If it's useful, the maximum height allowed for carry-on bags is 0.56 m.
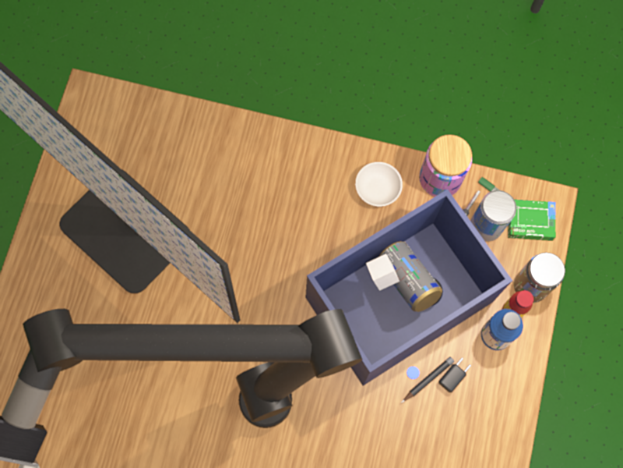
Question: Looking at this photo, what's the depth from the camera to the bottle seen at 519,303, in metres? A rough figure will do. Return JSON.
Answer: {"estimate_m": 1.8}

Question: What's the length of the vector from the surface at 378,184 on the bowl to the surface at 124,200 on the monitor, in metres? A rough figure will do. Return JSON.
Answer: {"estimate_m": 0.6}

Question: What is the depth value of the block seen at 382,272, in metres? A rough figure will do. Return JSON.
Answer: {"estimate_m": 1.7}

